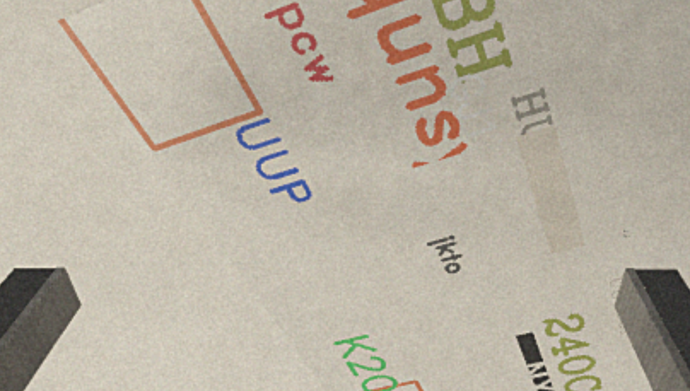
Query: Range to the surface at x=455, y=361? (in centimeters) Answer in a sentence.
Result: Along the camera's viewing axis, the surface at x=455, y=361 is 17.1 cm out.
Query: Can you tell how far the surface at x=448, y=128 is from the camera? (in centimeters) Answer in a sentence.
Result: Relative to the camera, the surface at x=448, y=128 sits at a depth of 12.1 cm.
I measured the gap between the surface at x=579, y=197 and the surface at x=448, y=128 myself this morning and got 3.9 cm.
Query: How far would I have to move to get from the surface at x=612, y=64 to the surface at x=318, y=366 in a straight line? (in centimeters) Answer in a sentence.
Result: A straight line from the surface at x=612, y=64 to the surface at x=318, y=366 would be 12.6 cm long.
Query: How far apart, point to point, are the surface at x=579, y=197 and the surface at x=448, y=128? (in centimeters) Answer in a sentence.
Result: A straight line from the surface at x=579, y=197 to the surface at x=448, y=128 would be 3.9 cm long.
